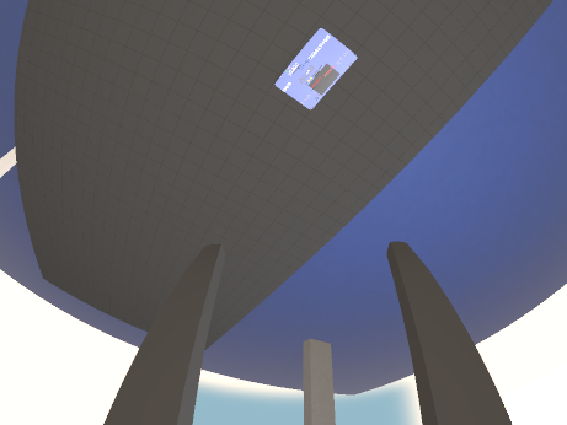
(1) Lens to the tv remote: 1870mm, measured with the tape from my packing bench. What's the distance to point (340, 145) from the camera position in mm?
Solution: 331mm
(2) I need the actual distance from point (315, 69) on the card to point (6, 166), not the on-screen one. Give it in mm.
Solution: 1325mm
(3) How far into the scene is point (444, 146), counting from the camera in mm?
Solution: 1222mm
